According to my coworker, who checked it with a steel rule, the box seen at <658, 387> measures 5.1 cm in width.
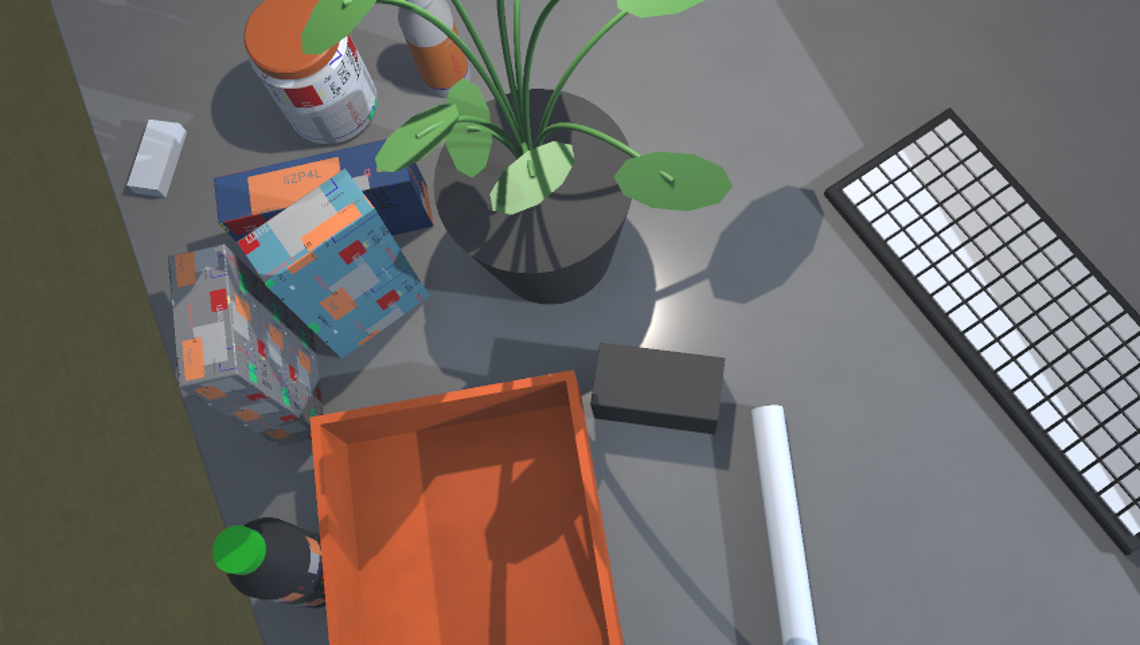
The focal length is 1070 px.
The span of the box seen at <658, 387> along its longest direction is 8.4 cm.
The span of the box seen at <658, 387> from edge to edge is 5.1 cm.
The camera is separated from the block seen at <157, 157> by 84.3 cm.
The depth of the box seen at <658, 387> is 72.1 cm.
